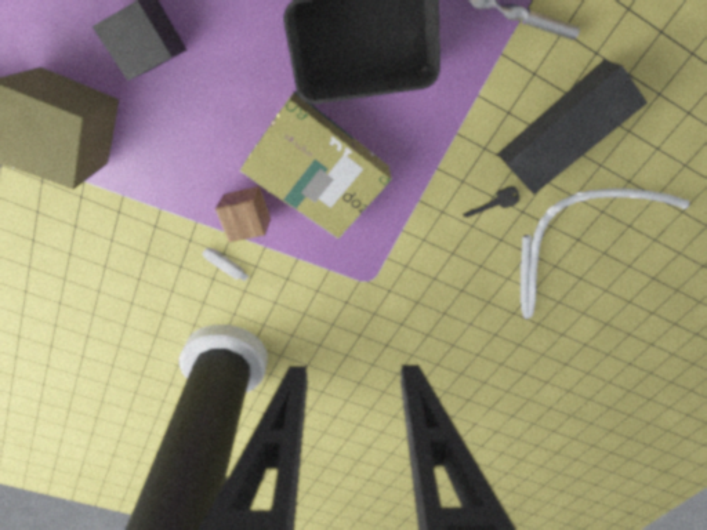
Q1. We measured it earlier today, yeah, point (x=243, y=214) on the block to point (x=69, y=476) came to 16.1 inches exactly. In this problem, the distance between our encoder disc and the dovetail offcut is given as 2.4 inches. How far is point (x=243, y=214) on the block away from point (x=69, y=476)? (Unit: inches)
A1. 16.1

